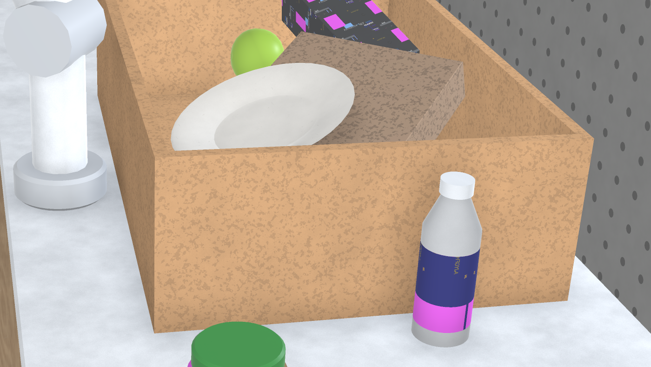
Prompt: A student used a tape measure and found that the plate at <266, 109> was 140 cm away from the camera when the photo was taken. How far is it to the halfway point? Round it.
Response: 70 cm

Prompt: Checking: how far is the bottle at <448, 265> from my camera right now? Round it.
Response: 122 cm

